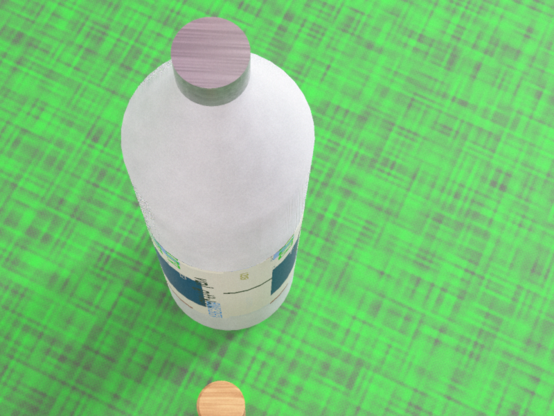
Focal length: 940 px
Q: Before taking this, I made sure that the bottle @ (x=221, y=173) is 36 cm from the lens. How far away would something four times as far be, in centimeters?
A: 144
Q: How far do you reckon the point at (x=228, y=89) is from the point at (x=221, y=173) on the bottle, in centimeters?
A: 4.6
